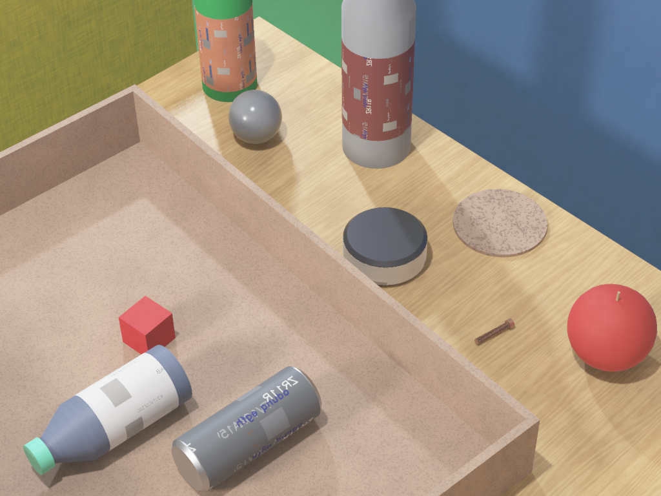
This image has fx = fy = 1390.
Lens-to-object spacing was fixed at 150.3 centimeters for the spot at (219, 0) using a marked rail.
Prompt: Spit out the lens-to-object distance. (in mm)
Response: 1503

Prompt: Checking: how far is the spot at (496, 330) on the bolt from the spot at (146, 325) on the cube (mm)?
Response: 334

